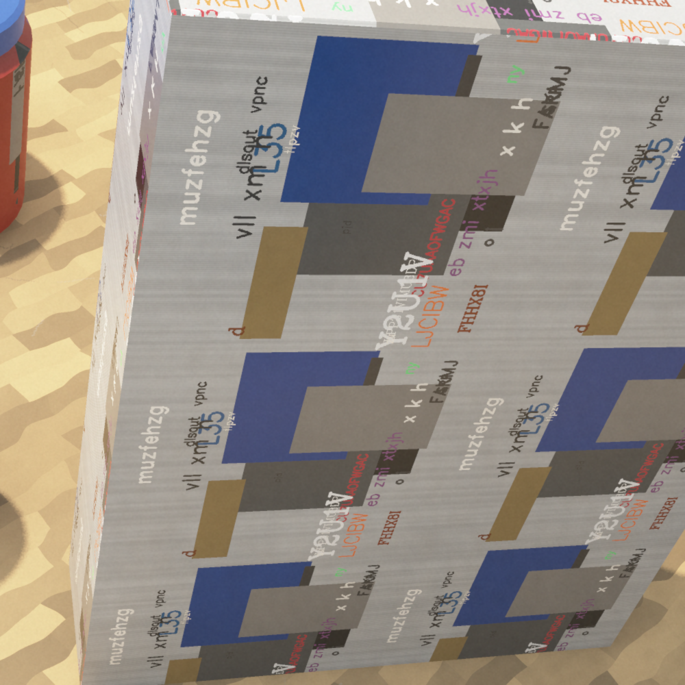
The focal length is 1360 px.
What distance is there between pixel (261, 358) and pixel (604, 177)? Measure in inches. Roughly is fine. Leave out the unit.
4
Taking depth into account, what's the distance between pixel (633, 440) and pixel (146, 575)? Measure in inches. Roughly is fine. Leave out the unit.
6
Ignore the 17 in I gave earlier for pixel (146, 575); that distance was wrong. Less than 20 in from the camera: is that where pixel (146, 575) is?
yes
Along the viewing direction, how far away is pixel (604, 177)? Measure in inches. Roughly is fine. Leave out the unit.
13
